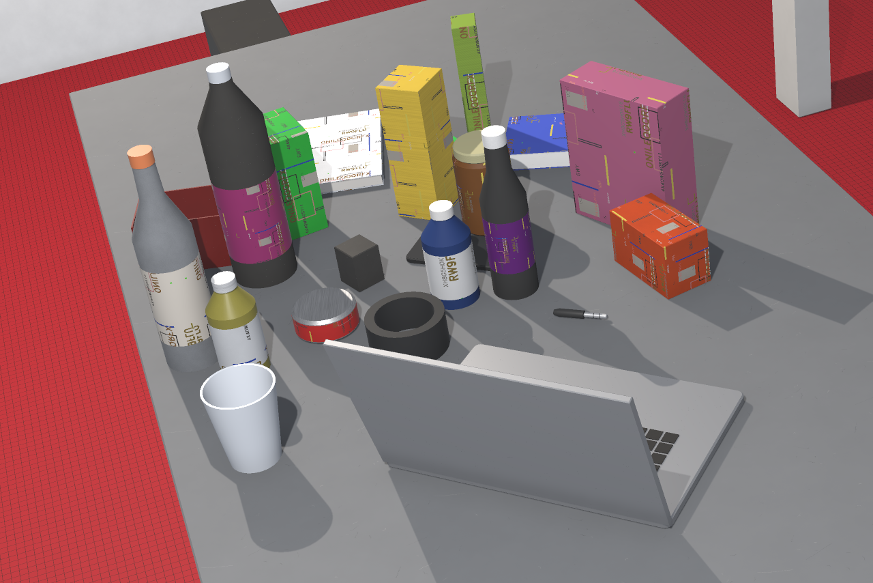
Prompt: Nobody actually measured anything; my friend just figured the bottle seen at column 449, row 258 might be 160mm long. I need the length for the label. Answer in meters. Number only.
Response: 0.15

